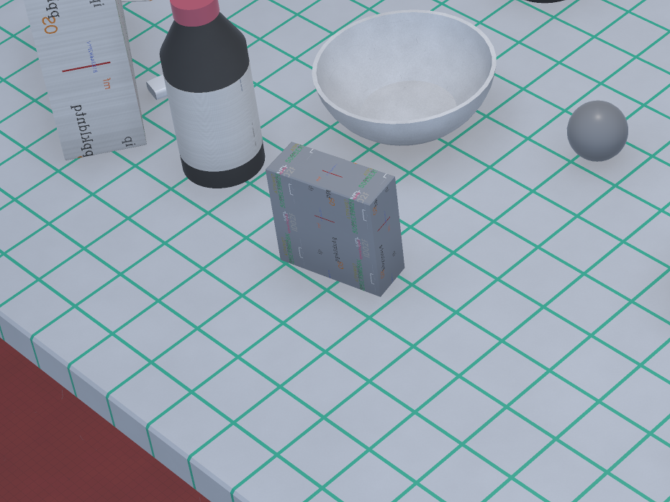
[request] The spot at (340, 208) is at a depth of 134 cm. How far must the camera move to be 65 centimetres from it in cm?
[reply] That comes to 69 centimetres.
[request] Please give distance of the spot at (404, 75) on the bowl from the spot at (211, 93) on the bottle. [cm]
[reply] 19.7 centimetres
